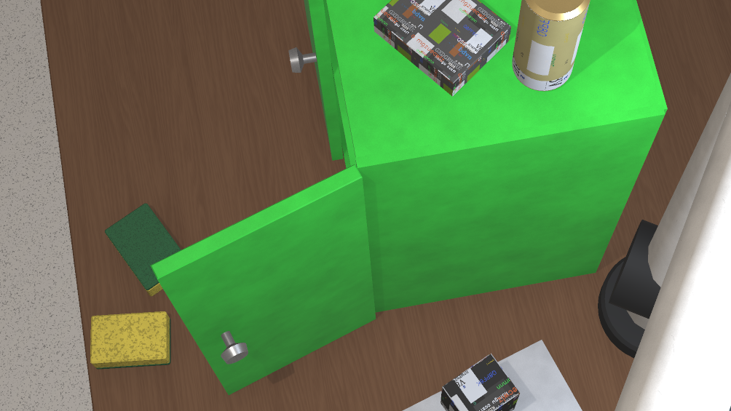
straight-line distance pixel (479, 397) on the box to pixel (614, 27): 17.9 inches
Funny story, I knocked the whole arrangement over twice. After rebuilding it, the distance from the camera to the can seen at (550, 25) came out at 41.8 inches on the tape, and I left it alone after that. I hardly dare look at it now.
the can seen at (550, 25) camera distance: 41.8 inches
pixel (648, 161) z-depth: 65.5 inches
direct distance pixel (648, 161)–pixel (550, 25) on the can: 25.4 inches
